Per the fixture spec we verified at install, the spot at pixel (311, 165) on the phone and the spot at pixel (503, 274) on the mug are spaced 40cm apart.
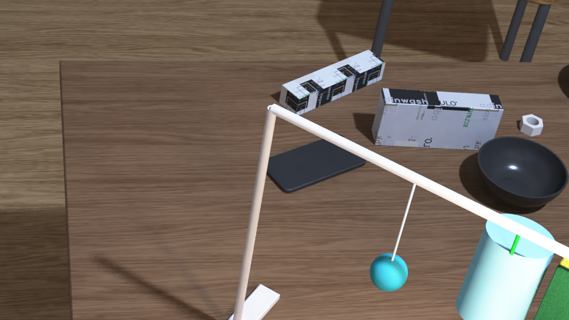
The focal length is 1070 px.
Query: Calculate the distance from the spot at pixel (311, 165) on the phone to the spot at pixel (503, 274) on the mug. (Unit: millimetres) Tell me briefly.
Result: 400 mm
